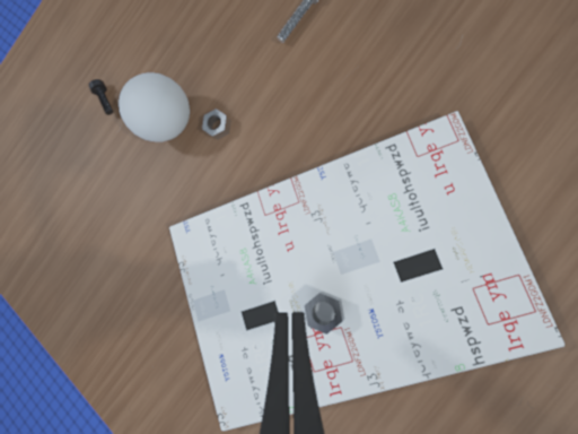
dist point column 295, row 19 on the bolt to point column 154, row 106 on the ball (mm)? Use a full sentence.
Going straight from point column 295, row 19 on the bolt to point column 154, row 106 on the ball covers 106 mm.

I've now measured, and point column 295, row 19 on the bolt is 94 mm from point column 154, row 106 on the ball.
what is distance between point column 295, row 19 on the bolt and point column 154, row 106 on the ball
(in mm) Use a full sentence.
Taking depth into account, point column 295, row 19 on the bolt and point column 154, row 106 on the ball are 94 mm apart.

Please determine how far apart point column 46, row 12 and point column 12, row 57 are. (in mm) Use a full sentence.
The direct distance between point column 46, row 12 and point column 12, row 57 works out to 42 mm.

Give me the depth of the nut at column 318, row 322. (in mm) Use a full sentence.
The range from the camera to the nut at column 318, row 322 is 168 mm.

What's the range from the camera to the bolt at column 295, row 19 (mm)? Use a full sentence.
The range from the camera to the bolt at column 295, row 19 is 200 mm.

